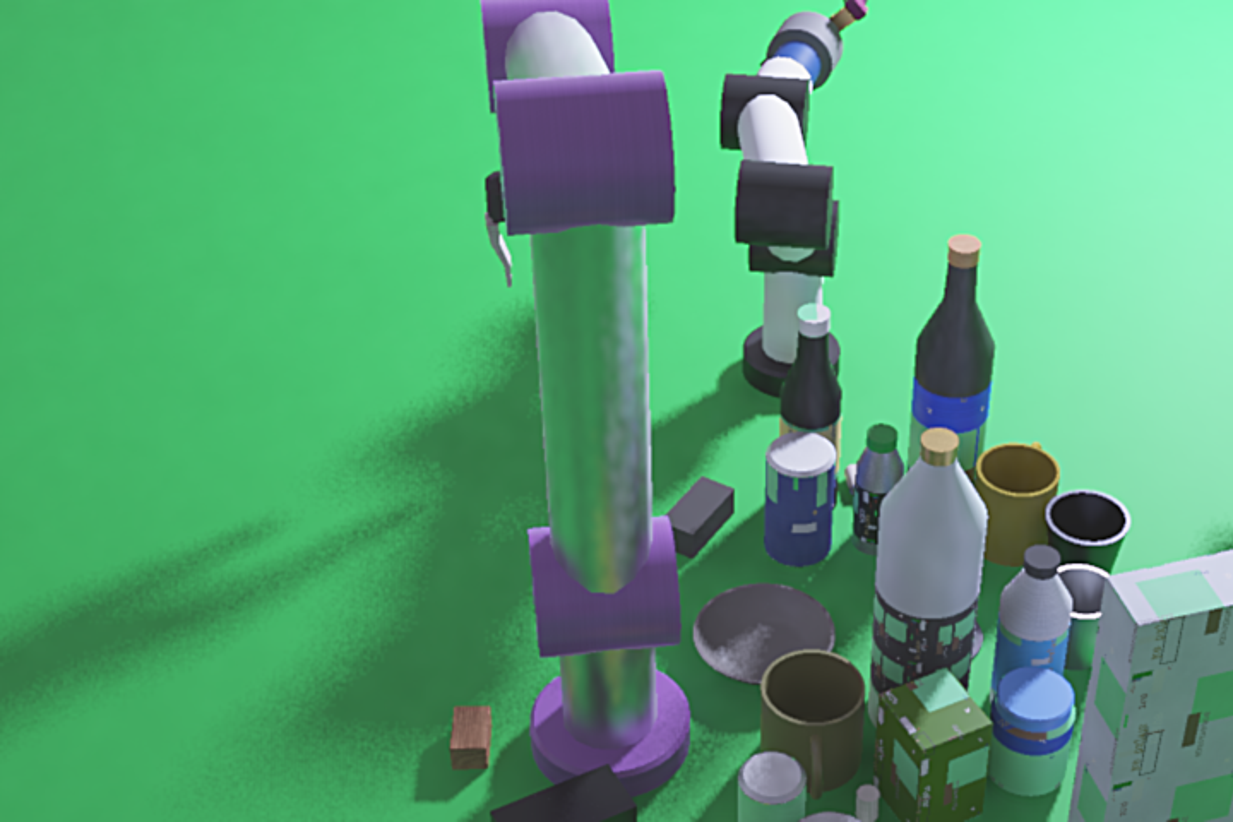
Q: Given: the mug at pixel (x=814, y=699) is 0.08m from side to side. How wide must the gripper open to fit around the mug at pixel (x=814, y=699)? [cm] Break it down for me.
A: True size: about 8.0 cm, as given
No estimate is needed, so the answer is 8.0 cm.
